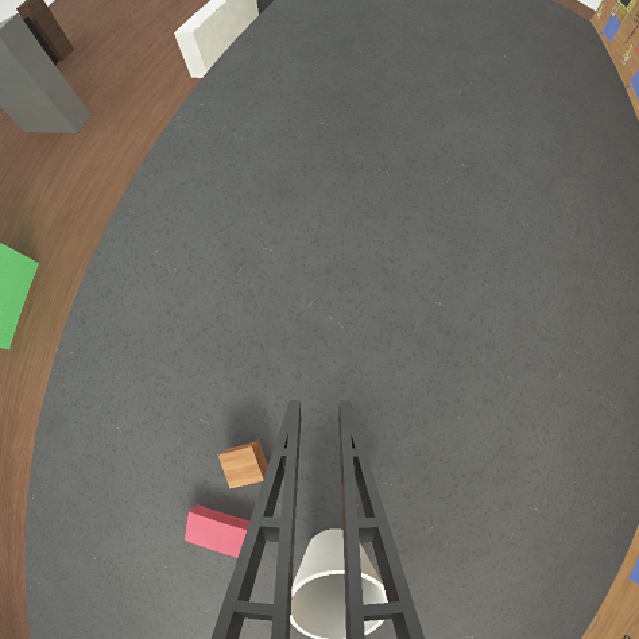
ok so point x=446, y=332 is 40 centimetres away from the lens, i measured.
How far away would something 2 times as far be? Going by the figure you gave, it's 80 centimetres.
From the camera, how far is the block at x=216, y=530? The camera is 33 centimetres from the block at x=216, y=530.
